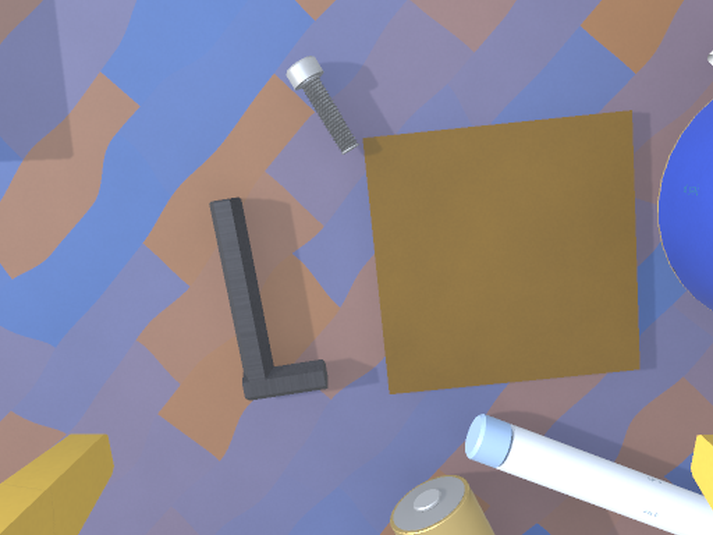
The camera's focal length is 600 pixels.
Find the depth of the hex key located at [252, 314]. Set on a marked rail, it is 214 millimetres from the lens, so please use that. 214 millimetres
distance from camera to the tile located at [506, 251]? 214 millimetres
